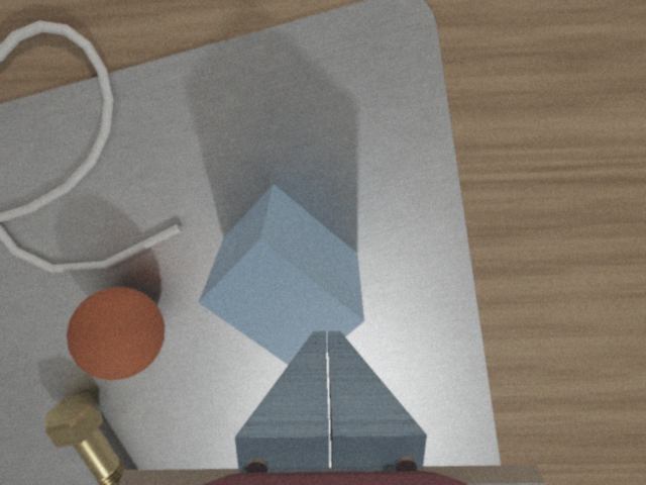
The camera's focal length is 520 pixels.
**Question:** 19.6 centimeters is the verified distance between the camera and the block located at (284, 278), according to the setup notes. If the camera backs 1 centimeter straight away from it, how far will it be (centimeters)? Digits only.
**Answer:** 20.6

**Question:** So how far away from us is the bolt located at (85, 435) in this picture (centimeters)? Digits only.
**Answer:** 28.2

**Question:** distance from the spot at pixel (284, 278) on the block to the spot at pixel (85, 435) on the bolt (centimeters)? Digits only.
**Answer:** 17.1

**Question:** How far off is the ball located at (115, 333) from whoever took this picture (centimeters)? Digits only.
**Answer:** 22.9

